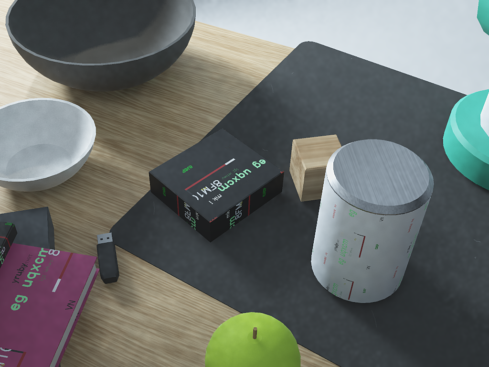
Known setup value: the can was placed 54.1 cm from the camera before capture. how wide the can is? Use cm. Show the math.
Depth ≈ 54.1 cm (from the question)
Endpoints: (320, 205), (416, 237)
Size in the image = sqrt((416 - 320)^2 + (237 - 205)^2) = 101 px
Focal length ≈ 630 px
Real size = depth * size in the image / focal length = 54.1 * 101 / 630 = 8.7 cm
